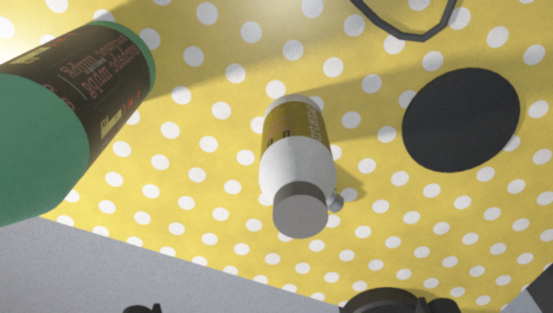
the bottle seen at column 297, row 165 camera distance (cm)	22
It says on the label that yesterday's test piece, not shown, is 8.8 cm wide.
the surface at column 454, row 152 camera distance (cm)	32
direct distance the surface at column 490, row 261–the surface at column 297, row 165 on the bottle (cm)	28
